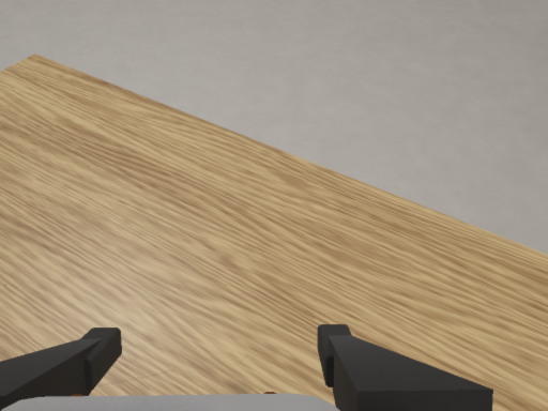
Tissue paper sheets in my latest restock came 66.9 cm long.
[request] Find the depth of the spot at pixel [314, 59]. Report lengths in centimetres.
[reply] about 174.3 cm
